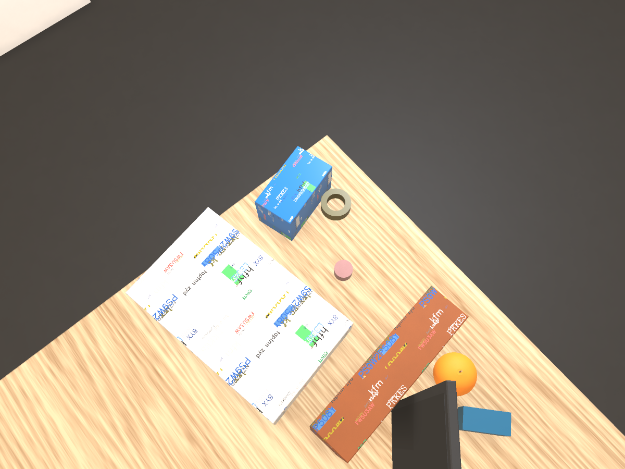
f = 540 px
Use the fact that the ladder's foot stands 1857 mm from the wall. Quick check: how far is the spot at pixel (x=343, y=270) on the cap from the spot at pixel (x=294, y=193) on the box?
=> 150 mm
